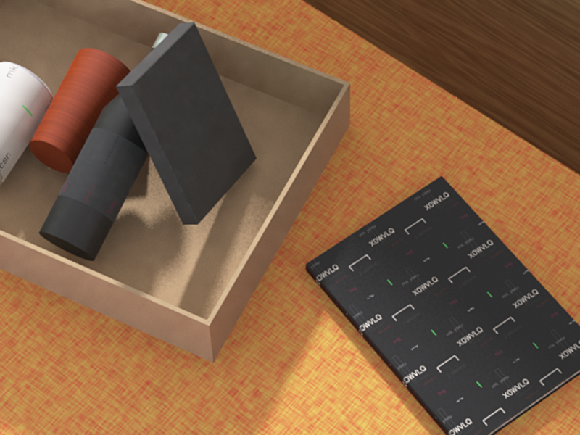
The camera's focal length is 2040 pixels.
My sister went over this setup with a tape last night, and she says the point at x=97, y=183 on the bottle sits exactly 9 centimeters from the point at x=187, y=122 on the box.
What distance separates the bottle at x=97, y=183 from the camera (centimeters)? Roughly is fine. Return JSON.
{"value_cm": 170}
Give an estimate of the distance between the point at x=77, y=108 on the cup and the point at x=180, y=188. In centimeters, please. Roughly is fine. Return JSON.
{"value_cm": 13}
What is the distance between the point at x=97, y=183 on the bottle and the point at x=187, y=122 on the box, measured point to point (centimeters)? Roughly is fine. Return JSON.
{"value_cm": 9}
